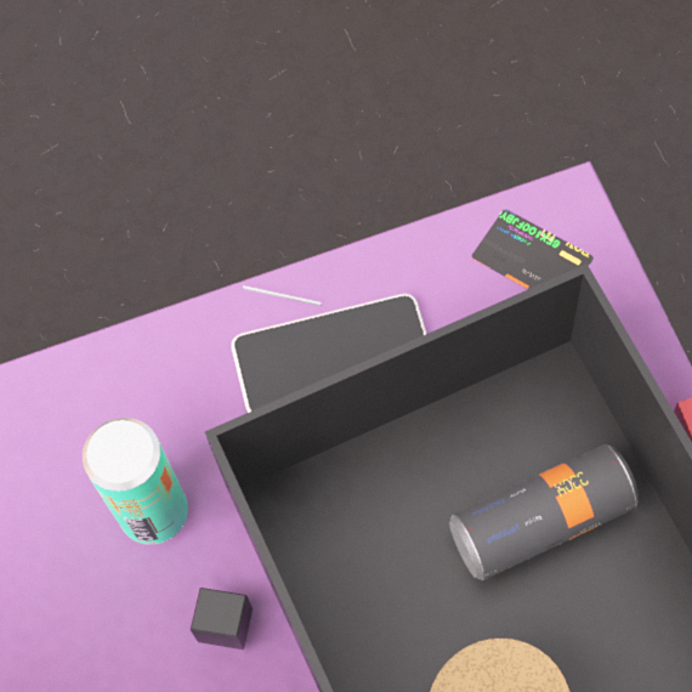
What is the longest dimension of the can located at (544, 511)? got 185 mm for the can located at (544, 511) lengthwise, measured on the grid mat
185 mm
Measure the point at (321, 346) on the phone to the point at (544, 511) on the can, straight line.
~310 mm
